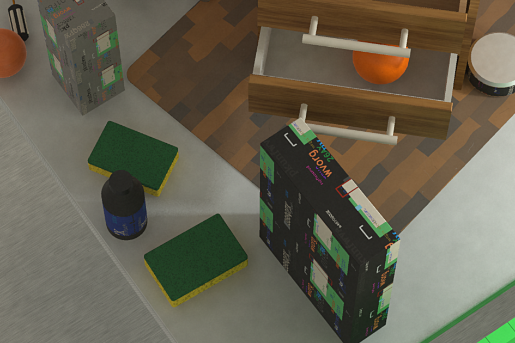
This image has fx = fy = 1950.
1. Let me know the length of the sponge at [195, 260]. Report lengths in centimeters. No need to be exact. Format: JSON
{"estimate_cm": 12}
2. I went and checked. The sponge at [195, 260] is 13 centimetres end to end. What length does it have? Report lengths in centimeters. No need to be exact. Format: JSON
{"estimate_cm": 13}
